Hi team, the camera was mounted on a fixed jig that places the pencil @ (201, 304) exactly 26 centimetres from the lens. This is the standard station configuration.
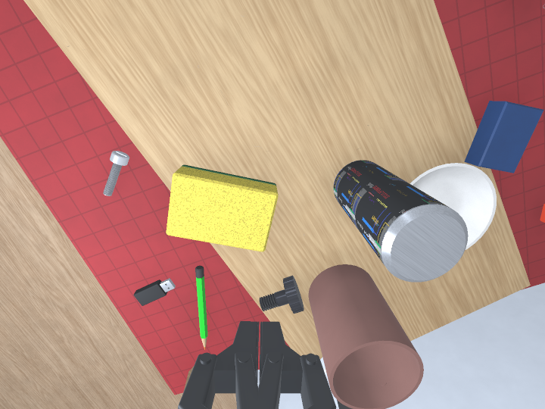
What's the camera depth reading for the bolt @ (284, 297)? 24.4 centimetres.
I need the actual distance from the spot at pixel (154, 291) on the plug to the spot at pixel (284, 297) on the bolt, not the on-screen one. 11 centimetres.
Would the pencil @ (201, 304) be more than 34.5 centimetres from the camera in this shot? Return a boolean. False
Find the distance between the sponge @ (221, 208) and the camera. 20.8 centimetres.
